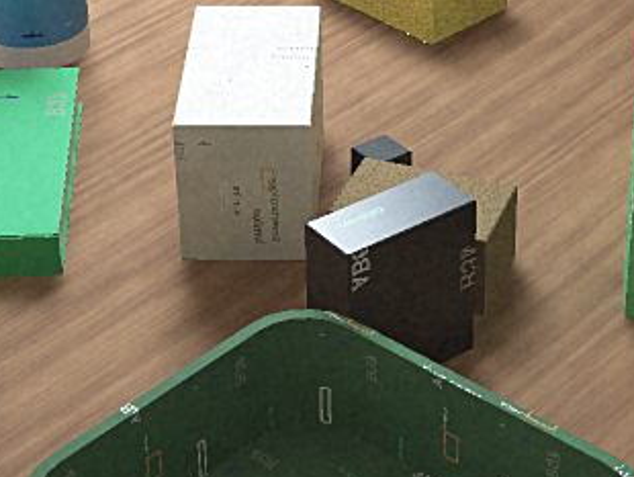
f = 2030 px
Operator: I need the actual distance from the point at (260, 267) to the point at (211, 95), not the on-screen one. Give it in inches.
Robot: The distance is about 3.4 inches.
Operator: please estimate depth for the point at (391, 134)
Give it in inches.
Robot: 42.2 inches, roughly.
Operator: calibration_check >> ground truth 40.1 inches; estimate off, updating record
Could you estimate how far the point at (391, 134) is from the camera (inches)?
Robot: I'll go with the given 40.1 inches.
